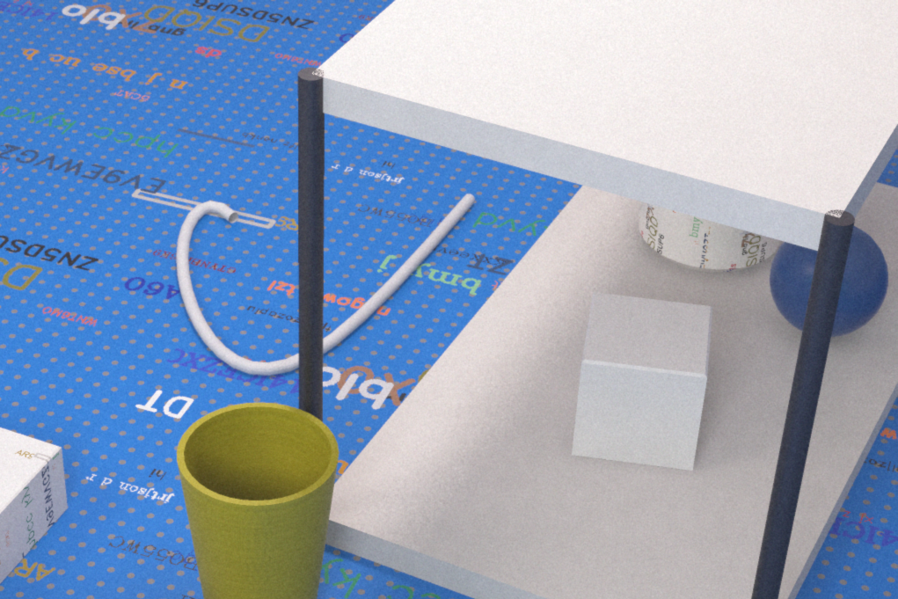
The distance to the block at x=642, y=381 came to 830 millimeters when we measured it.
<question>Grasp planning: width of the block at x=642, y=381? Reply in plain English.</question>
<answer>52 millimeters wide.</answer>
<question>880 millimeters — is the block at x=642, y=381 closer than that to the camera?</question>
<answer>Yep</answer>
